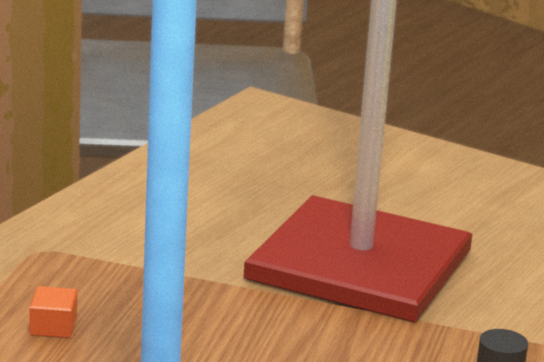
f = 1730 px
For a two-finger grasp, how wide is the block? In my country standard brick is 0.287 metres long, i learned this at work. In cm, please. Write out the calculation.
Distance ≈ 99.8 cm
Edges: (29, 310), (77, 313)
Span in pixels = √((77 − 29)² + (313 − 310)²) = 48 px
True span = distance × span in pixels / focal length = 99.8 × 48 / 1730 = 2.8 cm
